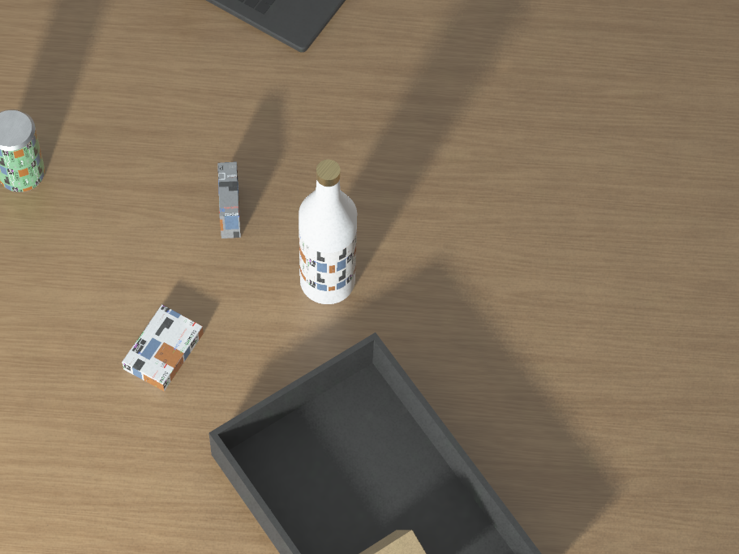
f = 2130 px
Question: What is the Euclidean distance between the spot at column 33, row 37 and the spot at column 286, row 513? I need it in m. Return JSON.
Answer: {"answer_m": 0.83}

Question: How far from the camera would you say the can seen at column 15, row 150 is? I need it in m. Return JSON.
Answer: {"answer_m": 2.88}

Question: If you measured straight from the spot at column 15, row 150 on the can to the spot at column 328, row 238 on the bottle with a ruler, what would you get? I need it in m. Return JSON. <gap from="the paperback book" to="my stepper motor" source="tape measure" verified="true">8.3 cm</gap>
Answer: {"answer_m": 0.46}

